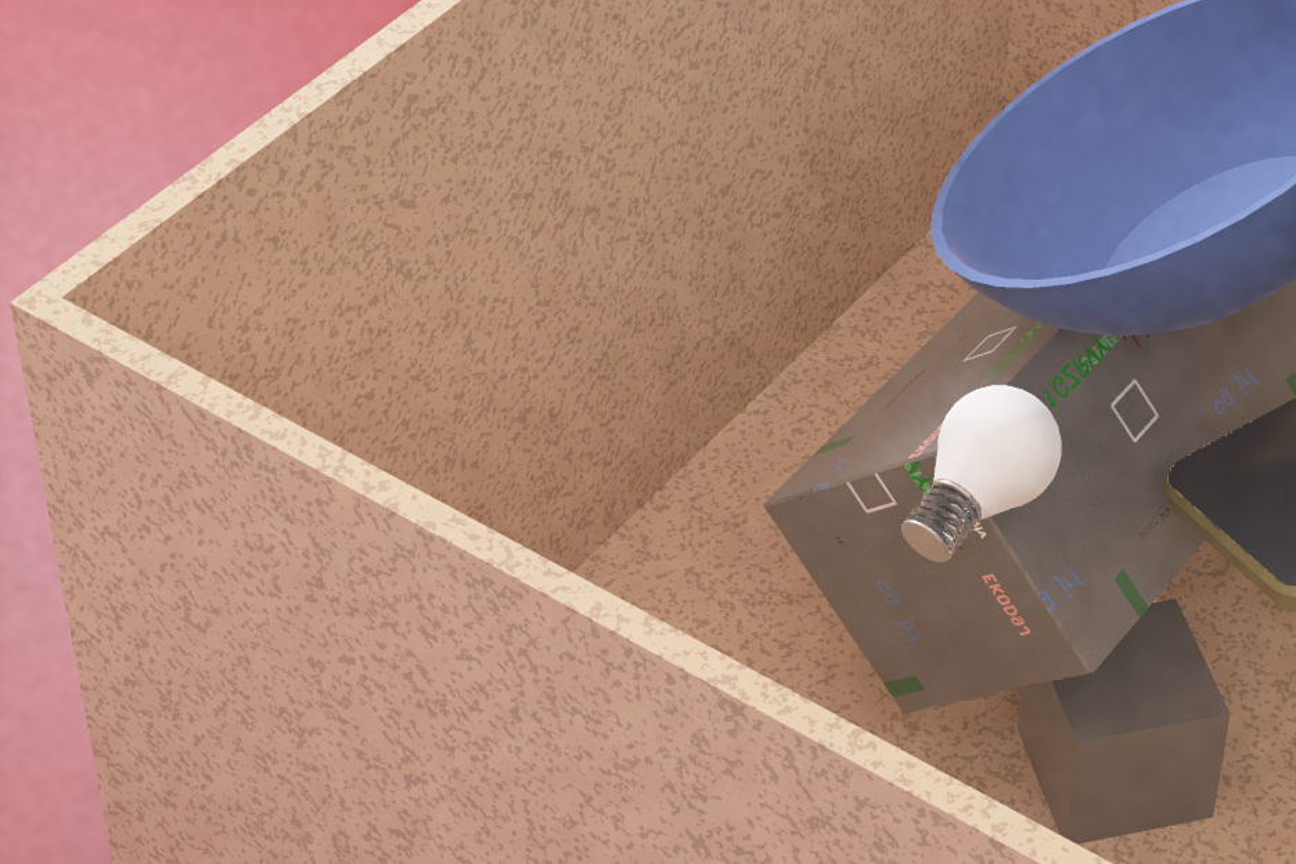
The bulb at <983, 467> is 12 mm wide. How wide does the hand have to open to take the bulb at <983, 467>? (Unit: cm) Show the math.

True span ≈ 1.2 cm (from the question)
So the width is 1.2 cm.
